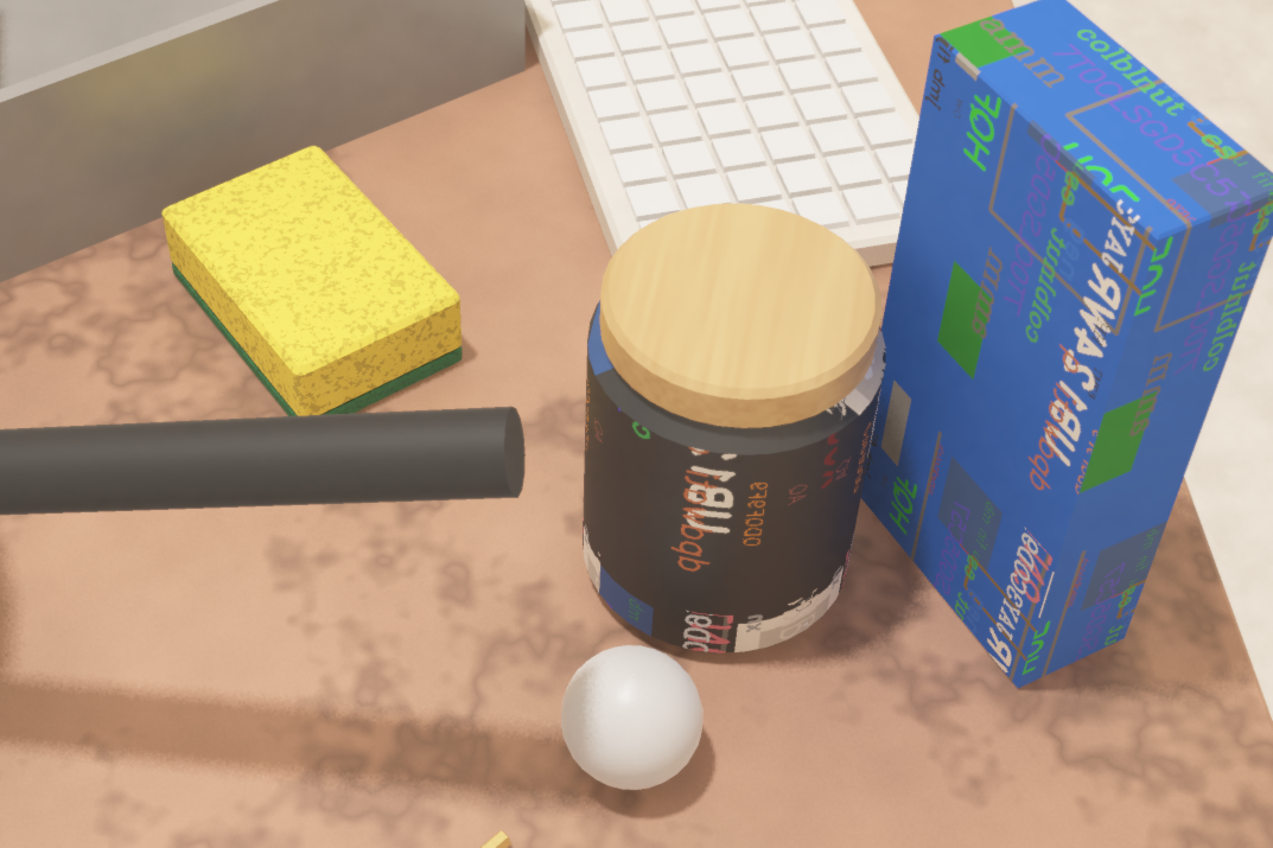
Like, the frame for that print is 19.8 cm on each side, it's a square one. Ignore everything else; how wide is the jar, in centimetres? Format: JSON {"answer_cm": 7.9}
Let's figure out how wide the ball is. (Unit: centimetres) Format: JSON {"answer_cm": 3.8}
